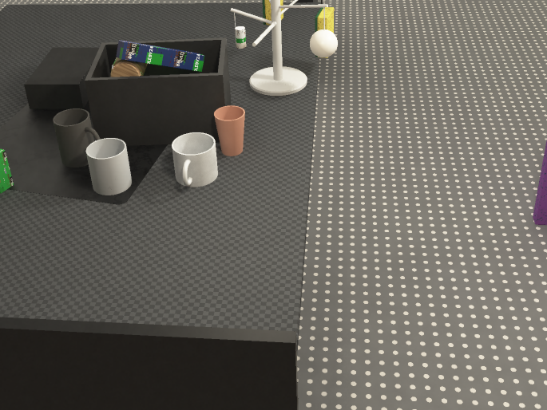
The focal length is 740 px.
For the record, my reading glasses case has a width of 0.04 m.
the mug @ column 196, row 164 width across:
0.09 m.
